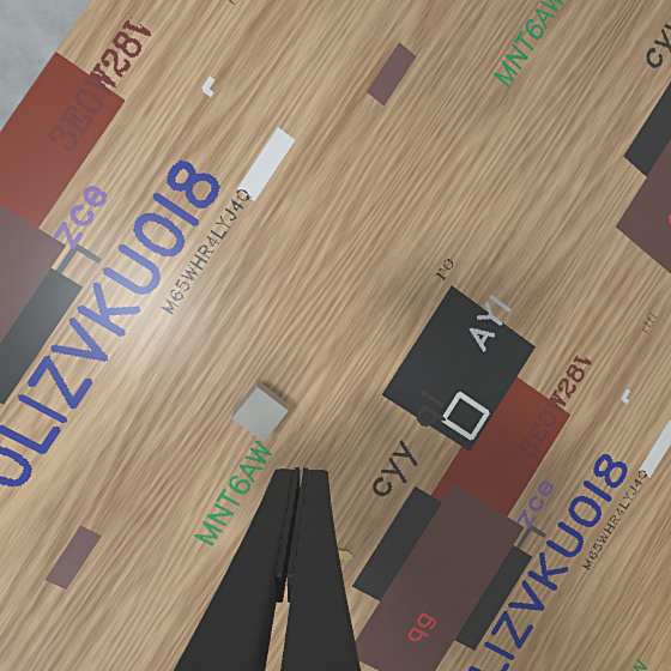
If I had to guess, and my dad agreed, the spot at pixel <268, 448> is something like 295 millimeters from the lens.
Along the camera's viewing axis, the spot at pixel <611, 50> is 260 millimeters out.
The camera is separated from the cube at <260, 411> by 219 millimeters.
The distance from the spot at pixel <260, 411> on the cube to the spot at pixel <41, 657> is 176 millimeters.
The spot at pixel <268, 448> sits 242 millimeters from the camera.
